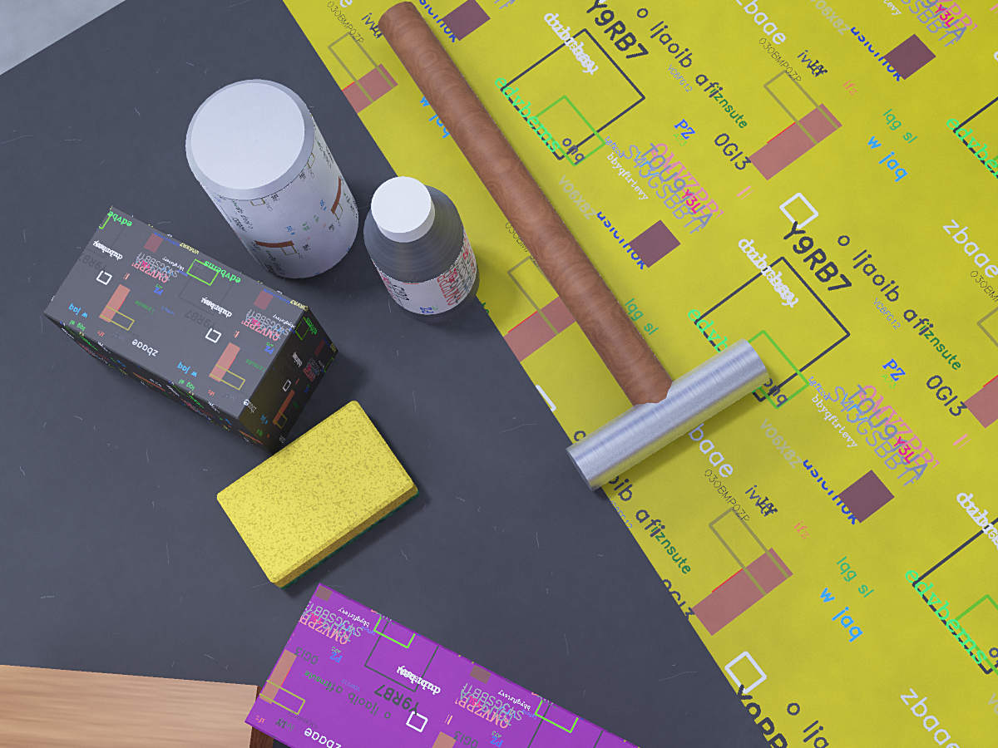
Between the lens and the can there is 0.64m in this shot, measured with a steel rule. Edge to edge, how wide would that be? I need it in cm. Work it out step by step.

Distance from the camera ~ 64.0 cm, as given
Opposite edges: (218, 208), (329, 151)
Size in the image = sqrt((329 - 218)**2 + (208 - 151)**2) = 125 px
Focal length ~ 1690 px
Real size = distance from the camera * size in the image / focal length = 64.0 * 125 / 1690 = 4.7 cm
